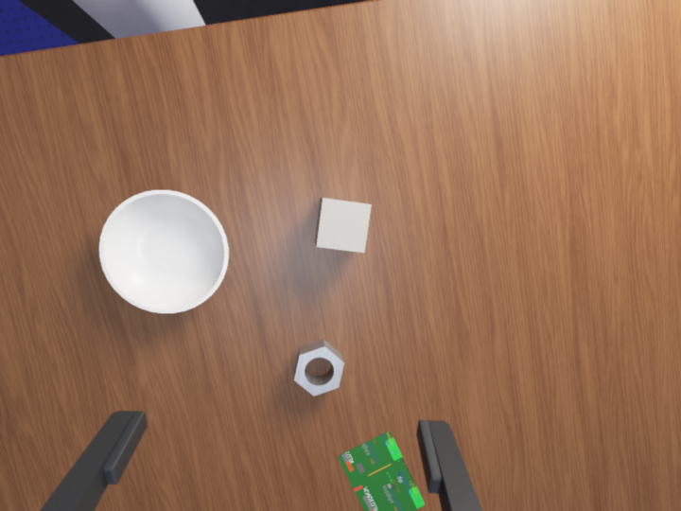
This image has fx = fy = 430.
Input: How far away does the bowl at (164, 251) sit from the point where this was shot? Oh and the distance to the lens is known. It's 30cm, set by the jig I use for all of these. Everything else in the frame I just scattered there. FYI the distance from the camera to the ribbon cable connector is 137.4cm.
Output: 30cm
